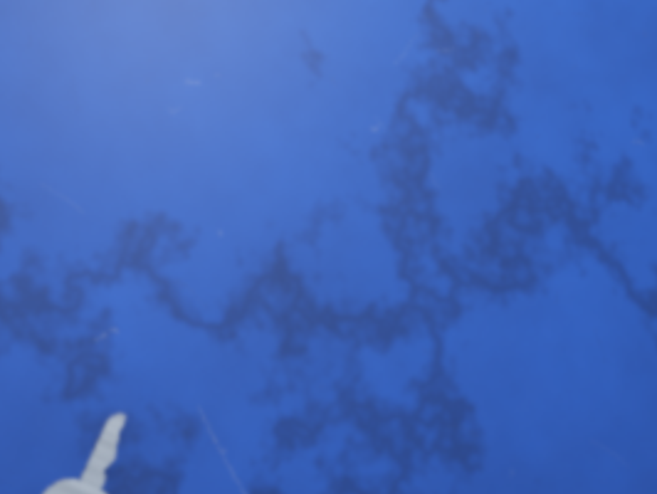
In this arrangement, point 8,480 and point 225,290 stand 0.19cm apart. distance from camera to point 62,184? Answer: 25.4cm or so.
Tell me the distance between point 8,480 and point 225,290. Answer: About 8.5cm, going by the photo. Is 0.19cm a typo?
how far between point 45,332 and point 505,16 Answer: approx 21.3cm
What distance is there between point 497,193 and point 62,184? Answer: Looks like 15.7cm.
